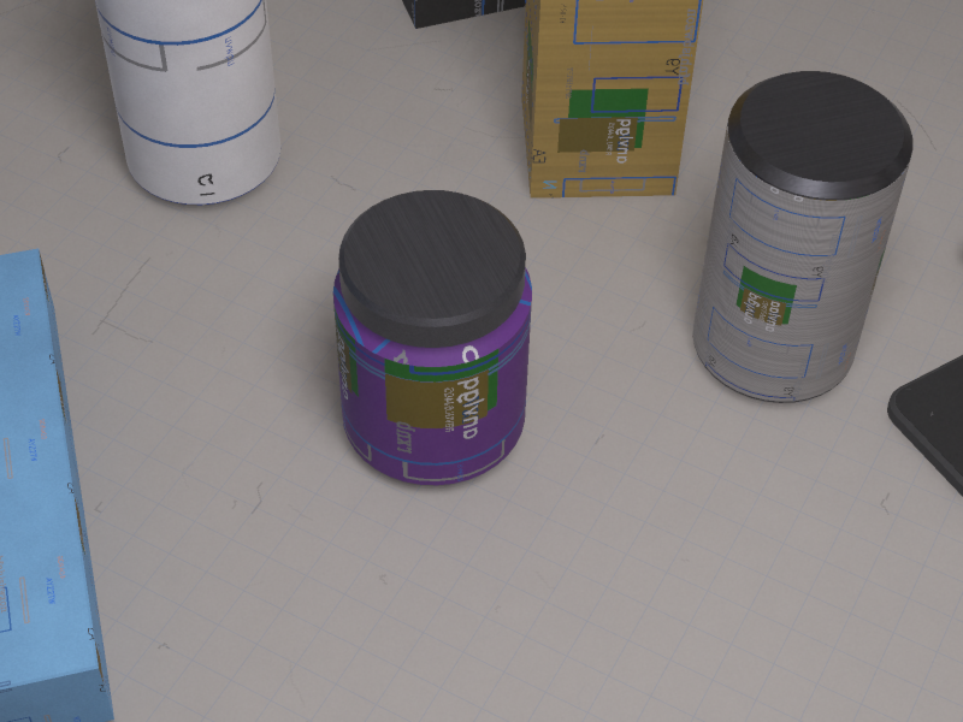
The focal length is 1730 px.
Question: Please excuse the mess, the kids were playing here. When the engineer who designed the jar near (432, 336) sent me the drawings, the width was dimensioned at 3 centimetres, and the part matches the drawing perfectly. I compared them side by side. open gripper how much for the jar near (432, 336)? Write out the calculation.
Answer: Actual size ≈ 3.0 cm (as stated)
No estimate is needed, so the answer is 3.0 cm.
